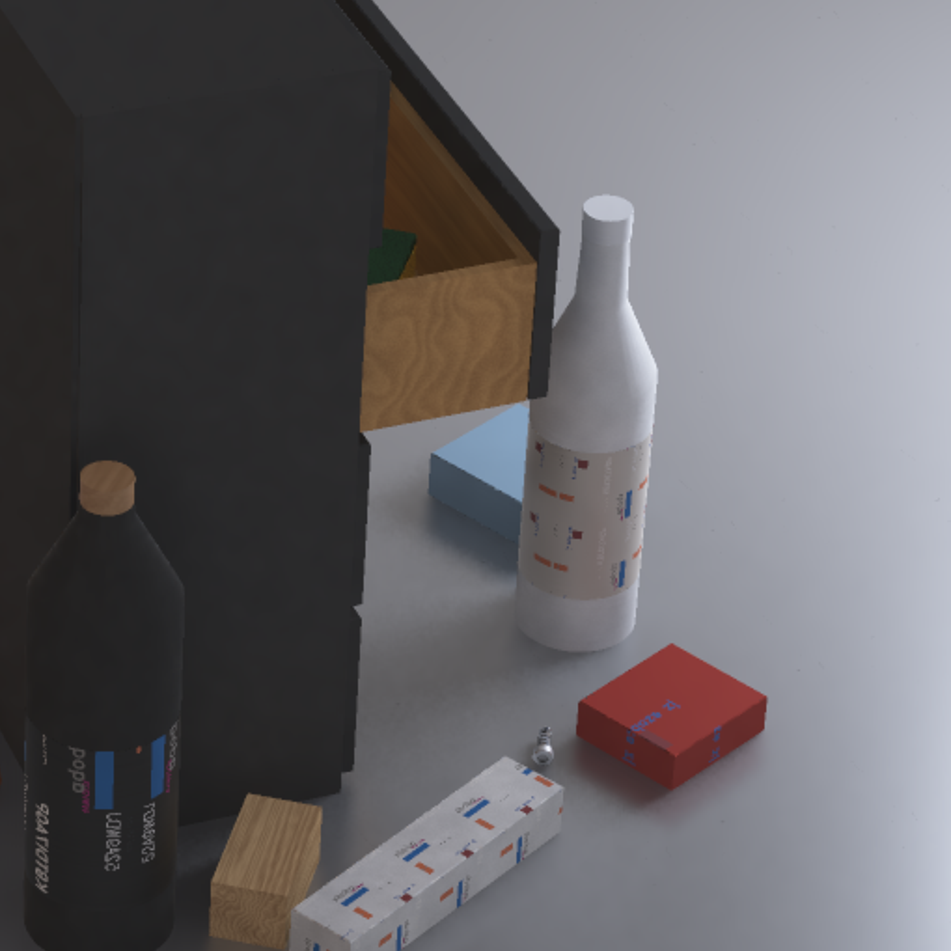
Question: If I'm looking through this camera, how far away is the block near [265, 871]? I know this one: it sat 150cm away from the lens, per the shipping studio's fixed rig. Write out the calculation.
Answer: Distance = 150.0 cm (from the question)
Answer: 150.0 cm
